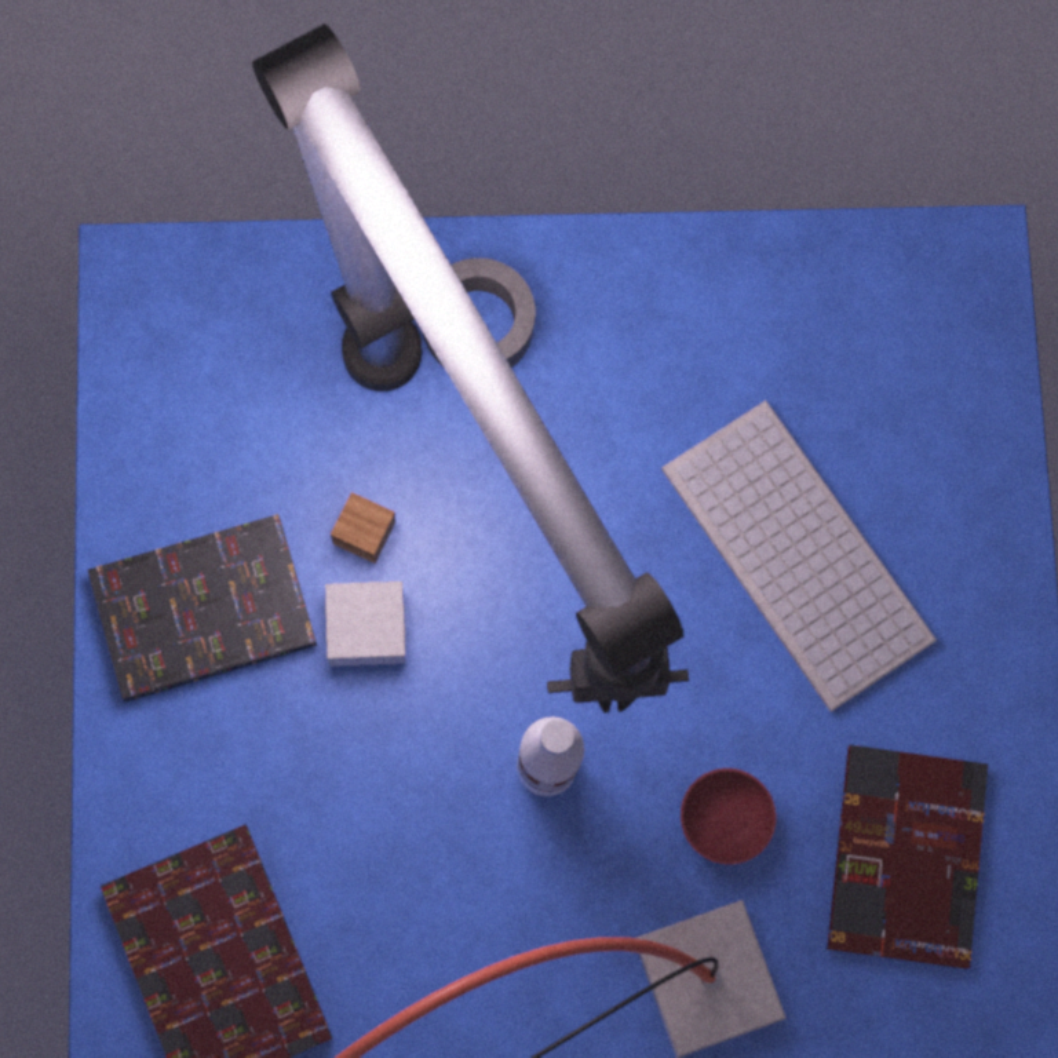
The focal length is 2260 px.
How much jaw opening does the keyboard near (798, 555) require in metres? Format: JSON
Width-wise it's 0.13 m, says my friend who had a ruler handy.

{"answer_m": 0.13}

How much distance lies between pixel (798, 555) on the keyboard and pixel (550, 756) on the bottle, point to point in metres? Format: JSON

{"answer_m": 0.39}

